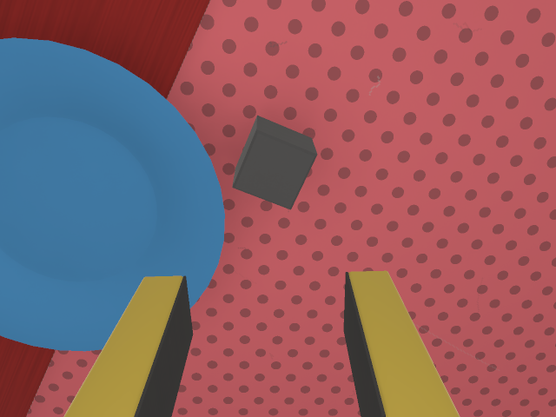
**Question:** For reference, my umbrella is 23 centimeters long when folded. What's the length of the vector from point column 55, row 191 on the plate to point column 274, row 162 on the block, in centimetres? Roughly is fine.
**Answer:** around 10 centimeters

